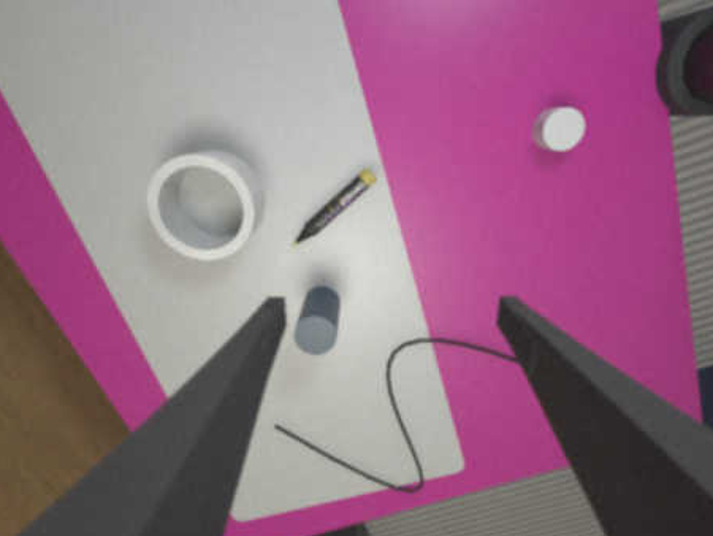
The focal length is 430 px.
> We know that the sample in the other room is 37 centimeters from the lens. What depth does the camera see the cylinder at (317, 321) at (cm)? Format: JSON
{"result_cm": 39.4}
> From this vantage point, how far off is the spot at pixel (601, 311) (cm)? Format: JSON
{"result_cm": 47.1}
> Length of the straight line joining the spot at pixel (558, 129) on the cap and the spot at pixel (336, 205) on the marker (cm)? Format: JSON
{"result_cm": 21.1}
